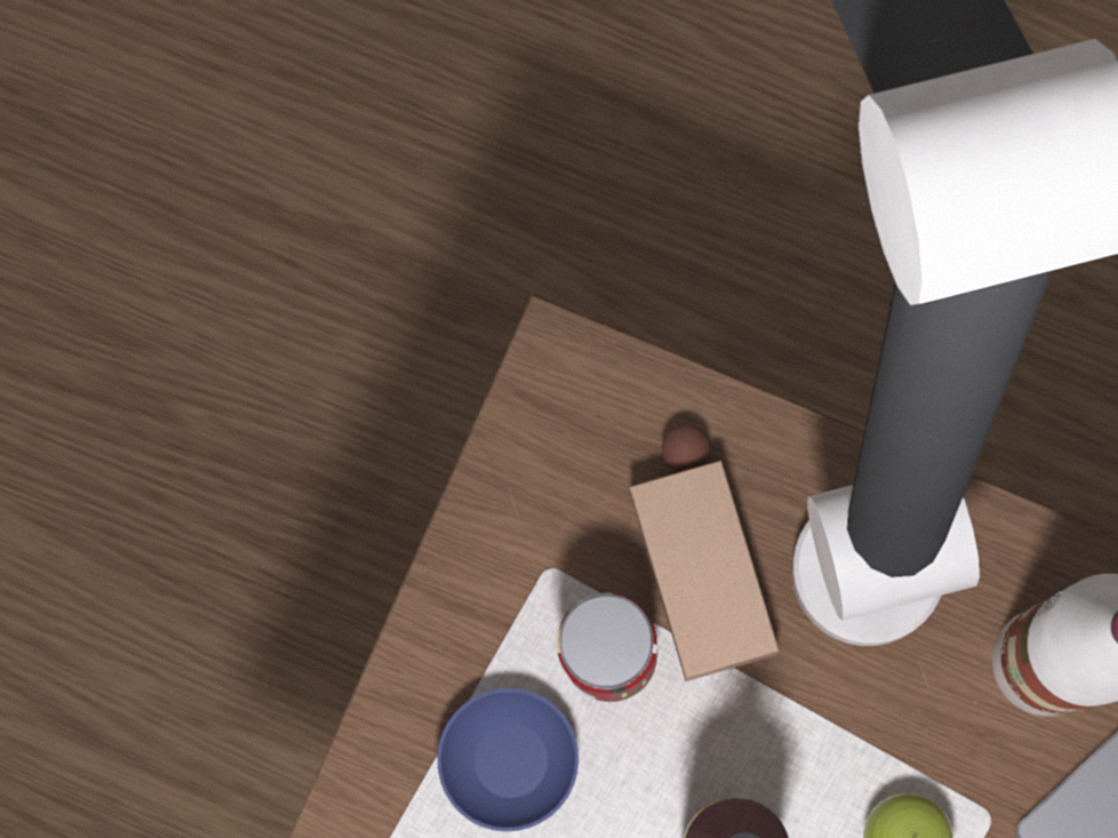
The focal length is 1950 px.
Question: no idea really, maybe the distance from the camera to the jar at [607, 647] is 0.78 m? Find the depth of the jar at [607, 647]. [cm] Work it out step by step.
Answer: Actual size ≈ 7.4 cm
Endpoints: (557, 647), (656, 647)
Size in the image = 656 - 557 = 99 px
Distance from the camera = focal length · actual size / size in the image = 1950 · 7.4 / 99 = 145.8 cm
